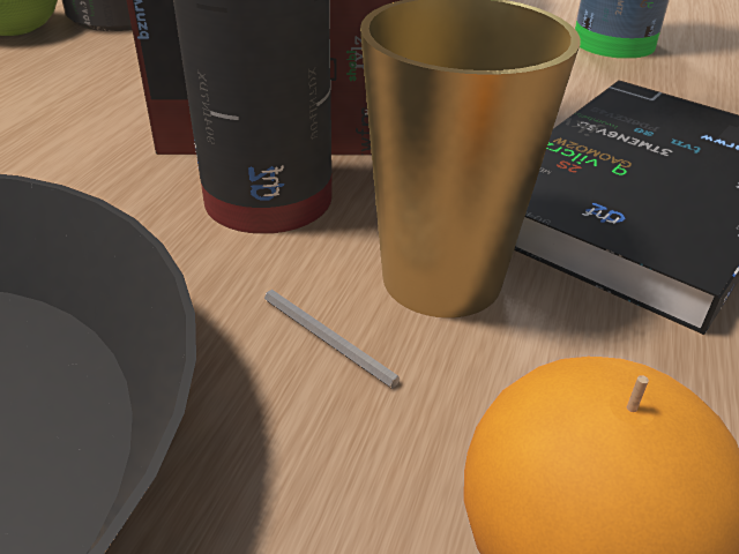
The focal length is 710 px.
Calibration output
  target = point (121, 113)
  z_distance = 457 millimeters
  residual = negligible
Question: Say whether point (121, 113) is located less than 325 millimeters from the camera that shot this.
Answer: no

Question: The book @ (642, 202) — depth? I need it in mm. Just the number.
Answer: 347

